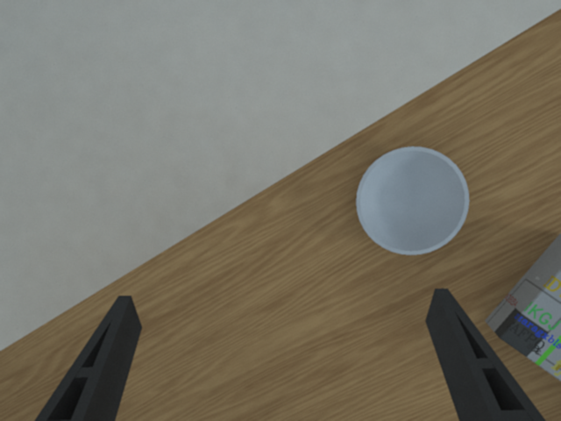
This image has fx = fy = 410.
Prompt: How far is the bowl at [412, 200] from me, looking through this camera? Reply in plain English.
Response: In camera coordinates, the bowl at [412, 200] has a depth of 324 mm.

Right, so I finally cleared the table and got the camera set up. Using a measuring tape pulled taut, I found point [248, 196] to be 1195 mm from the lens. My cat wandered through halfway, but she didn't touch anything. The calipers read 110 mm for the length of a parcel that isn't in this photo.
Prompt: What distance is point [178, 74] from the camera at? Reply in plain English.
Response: The camera is separated from point [178, 74] by 1180 mm.

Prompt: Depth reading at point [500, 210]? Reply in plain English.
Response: Seen from the camera, point [500, 210] lies at a depth of 303 mm.

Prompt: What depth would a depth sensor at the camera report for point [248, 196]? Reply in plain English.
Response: The distance between the lens and point [248, 196] is 1195 mm.

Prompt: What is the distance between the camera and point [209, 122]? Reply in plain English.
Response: Point [209, 122] is at a depth of 1185 mm.

